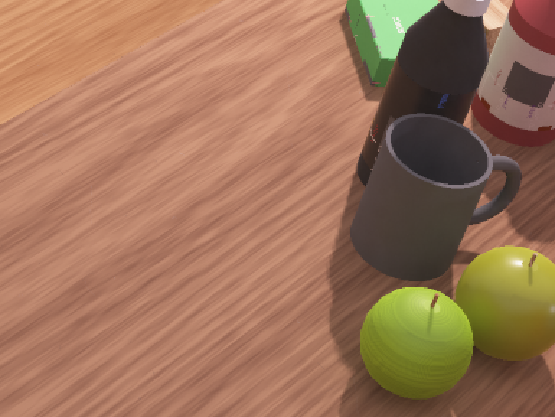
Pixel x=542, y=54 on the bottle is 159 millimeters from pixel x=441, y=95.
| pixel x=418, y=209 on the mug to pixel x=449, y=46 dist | 135 millimeters |
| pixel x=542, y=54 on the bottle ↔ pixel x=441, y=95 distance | 159 millimeters |
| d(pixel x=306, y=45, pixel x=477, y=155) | 276 millimeters |
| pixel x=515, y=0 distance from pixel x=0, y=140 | 472 millimeters |
